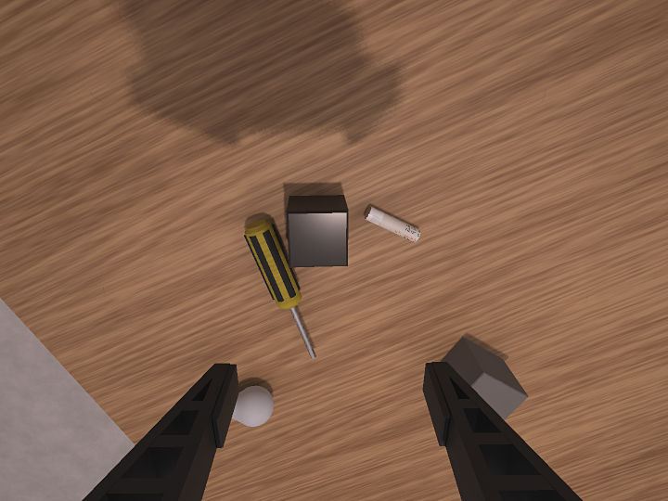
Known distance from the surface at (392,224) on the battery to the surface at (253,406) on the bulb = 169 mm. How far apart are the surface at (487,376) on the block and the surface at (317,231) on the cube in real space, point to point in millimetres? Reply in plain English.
Straight line: 156 mm.
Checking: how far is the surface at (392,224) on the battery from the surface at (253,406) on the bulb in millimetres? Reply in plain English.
It comes to 169 mm.
